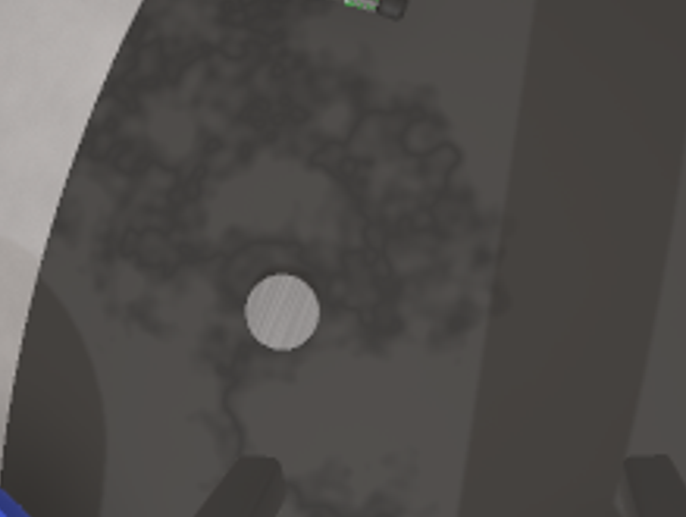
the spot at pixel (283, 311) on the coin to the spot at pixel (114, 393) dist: 2.6 inches.
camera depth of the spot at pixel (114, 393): 7.8 inches.
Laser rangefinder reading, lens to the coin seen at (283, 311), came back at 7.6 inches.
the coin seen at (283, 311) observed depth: 7.6 inches.
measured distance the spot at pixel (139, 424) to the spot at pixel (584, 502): 6.2 inches.
